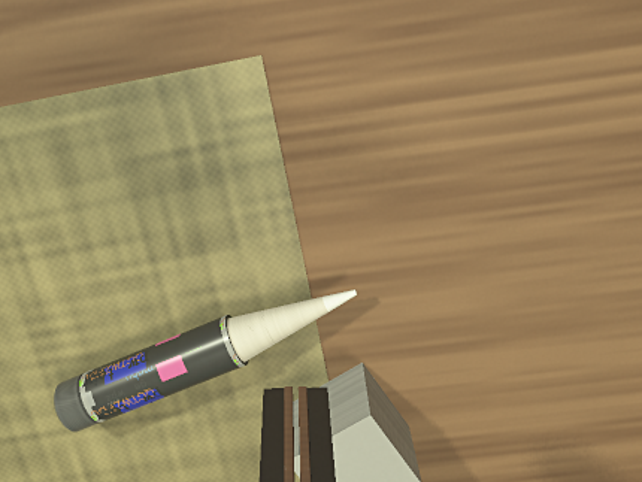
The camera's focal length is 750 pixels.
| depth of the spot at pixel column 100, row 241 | 23.4 cm |
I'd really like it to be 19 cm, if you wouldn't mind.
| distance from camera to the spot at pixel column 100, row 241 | 23.4 cm |
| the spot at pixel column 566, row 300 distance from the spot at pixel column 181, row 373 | 12.4 cm |
